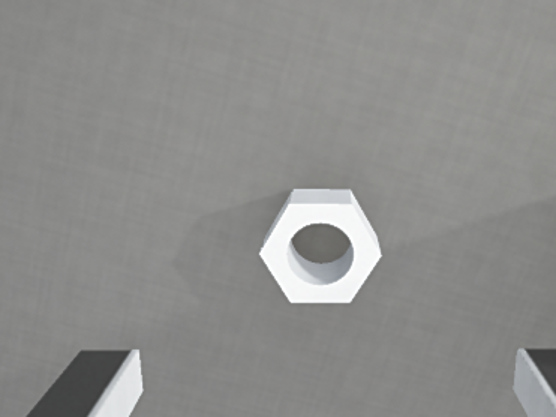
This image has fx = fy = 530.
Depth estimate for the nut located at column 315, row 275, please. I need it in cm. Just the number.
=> 17.2
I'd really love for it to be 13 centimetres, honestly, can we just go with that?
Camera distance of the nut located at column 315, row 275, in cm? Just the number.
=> 17.2
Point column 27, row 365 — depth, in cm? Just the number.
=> 20.3
